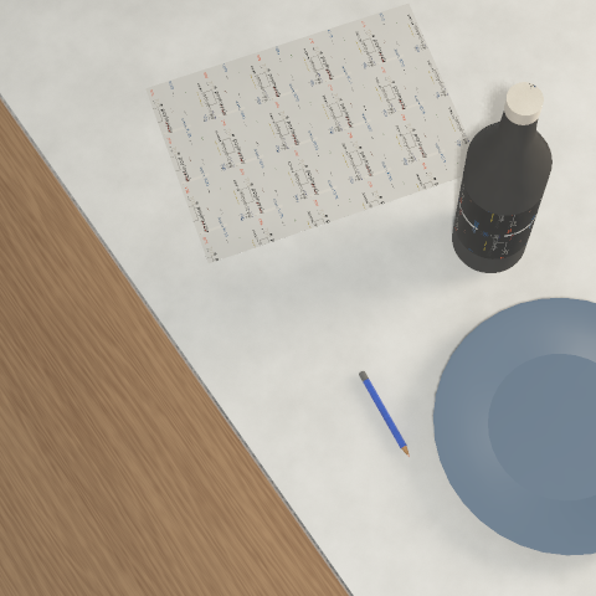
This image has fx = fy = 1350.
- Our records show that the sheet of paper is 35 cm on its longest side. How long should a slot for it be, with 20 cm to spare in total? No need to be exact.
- That comes to 55 cm.
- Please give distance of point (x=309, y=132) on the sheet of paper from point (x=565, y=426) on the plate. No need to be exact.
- Straight line: 48 cm.
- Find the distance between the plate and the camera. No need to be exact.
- 154 cm.
